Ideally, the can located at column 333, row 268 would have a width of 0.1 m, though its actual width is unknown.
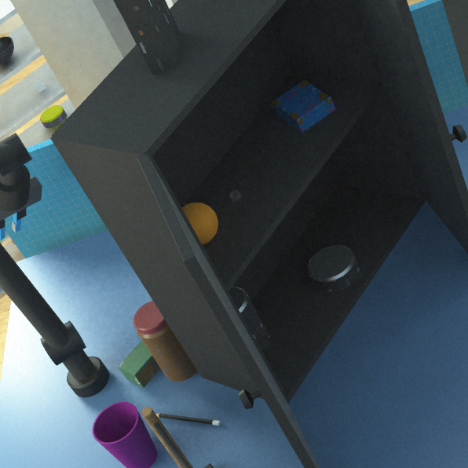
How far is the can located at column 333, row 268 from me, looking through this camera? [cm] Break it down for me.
Actual size ≈ 8.2 cm
Edges: (312, 279), (355, 257)
Size in the image = √((355 - 312)² + (279 - 257)²) = 48 px
Focal length ≈ 1080 px
Depth = focal length · actual size / size in the image = 1080 · 8.2 / 48 = 184.5 cm
